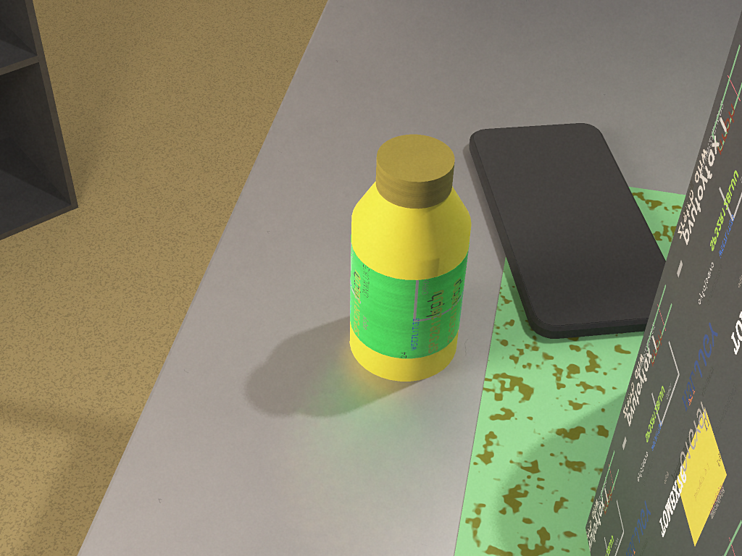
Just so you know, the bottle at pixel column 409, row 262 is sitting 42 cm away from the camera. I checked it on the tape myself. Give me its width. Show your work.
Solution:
Distance = 42.0 cm, as given
Opposite edges: (351, 256), (467, 259)
Apparent size = √((467 - 351)² + (259 - 256)²) = 116 px
Focal length ≈ 1040 px
Real size = distance × apparent size / focal length = 42.0 × 116 / 1040 = 4.7 cm
